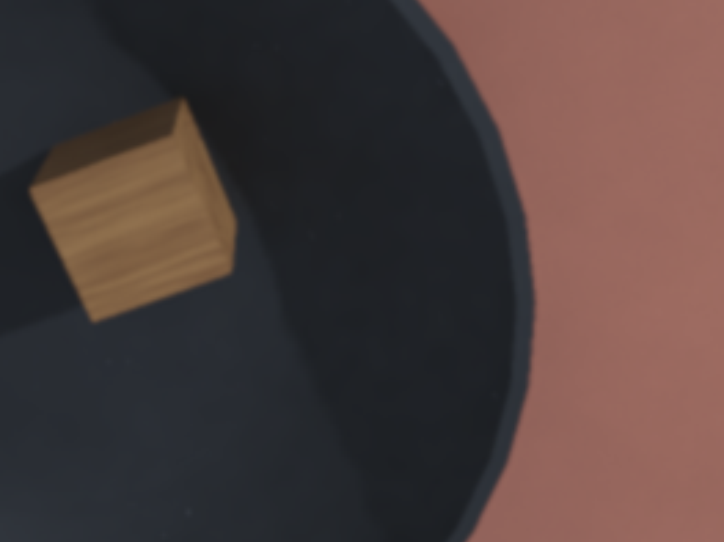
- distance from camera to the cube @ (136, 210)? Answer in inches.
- I'd estimate 8 inches.
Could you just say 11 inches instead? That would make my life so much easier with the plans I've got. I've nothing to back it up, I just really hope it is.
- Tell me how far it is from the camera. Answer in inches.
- Depth: 8 inches.
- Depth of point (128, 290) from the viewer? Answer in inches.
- Looks like 8 inches.
